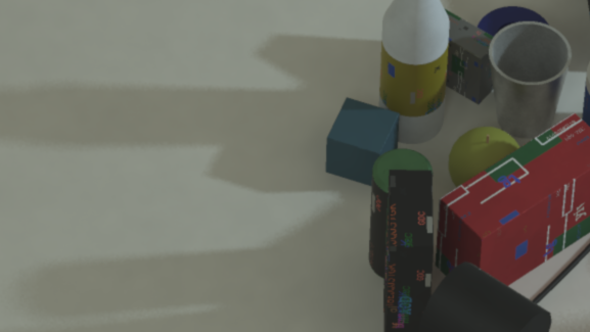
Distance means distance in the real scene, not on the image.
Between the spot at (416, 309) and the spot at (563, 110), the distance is 0.34 meters.
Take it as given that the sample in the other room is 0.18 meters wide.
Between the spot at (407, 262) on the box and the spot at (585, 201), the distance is 0.24 meters.
